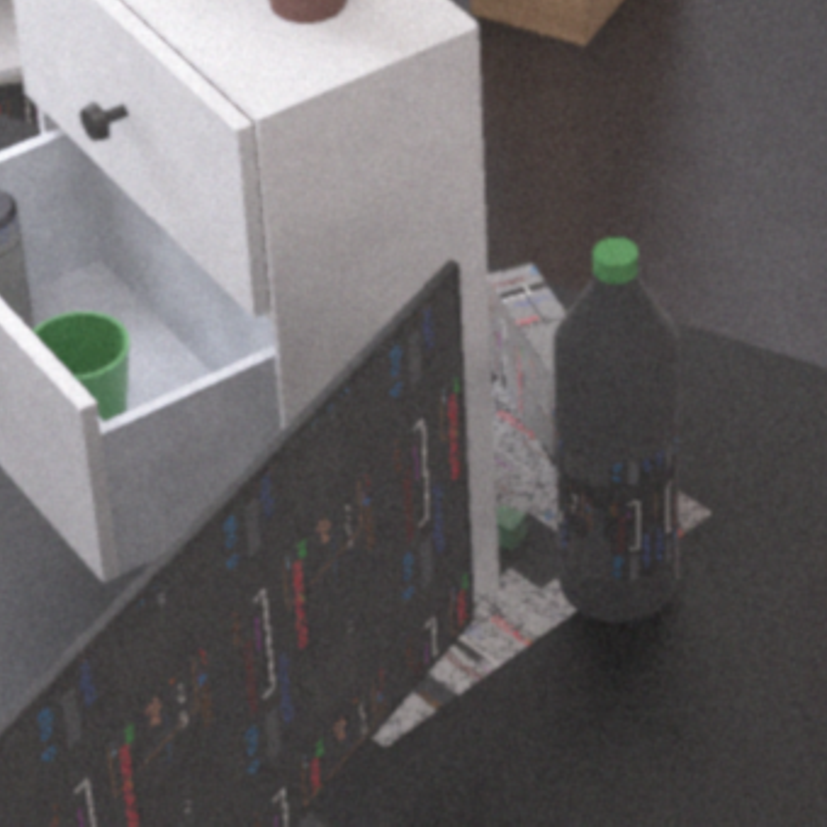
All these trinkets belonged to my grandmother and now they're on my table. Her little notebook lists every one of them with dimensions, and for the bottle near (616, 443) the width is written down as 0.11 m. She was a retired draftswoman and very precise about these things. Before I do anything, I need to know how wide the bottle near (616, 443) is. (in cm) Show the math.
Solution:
Physical size = 11.0 cm (given)
Answer: 11.0 cm
